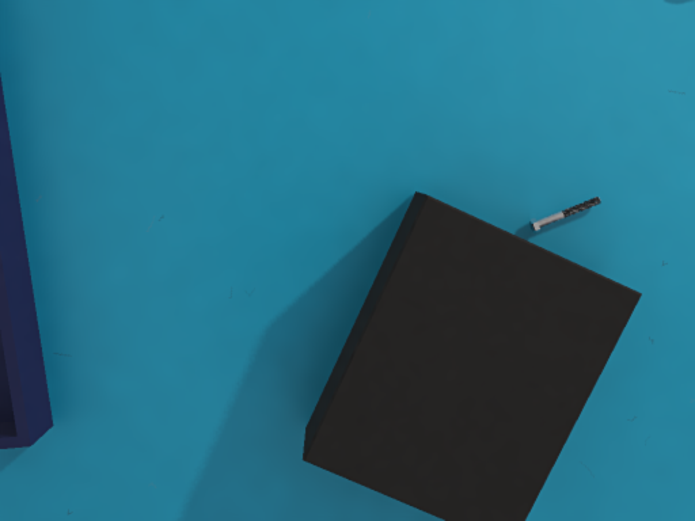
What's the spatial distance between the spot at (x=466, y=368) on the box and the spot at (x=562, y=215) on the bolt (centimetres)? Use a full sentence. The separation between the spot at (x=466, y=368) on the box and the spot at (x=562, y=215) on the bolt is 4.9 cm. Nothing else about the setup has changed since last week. The Euclidean distance from the spot at (x=466, y=368) on the box to the spot at (x=562, y=215) on the bolt measures 4.9 cm.
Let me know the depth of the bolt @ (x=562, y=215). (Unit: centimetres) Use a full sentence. The bolt @ (x=562, y=215) sits 18 cm from the camera.
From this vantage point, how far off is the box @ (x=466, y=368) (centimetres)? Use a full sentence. The box @ (x=466, y=368) sits 16.5 cm from the camera.
